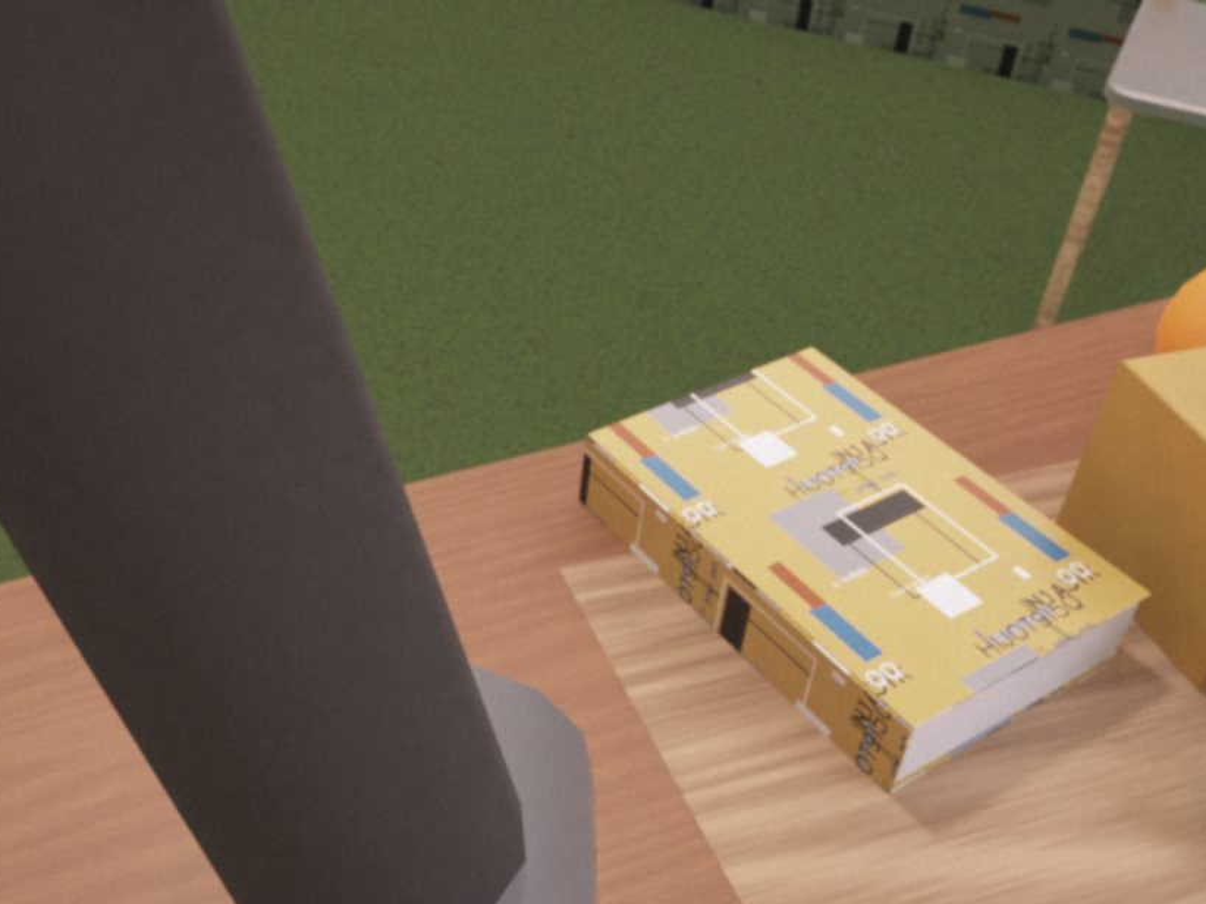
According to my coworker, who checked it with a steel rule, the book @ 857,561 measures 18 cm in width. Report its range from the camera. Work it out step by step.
True size ≈ 18.0 cm, as given
Edges: (701, 391), (1034, 708)
Apparent size = √((1034 − 701)² + (708 − 391)²) = 460 px
Focal length ≈ 1450 px
Distance from the camera = focal length × true size ÷ apparent size = 1450 × 18.0 ÷ 460 = 56.7 cm
